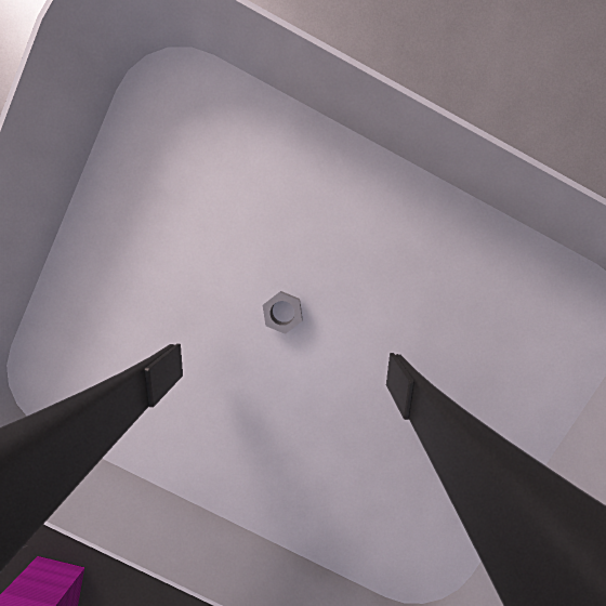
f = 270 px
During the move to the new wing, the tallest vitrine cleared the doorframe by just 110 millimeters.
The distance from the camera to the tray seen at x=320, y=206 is 143 millimeters.
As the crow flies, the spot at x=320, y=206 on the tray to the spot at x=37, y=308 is 169 millimeters.
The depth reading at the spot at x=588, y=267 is 144 millimeters.
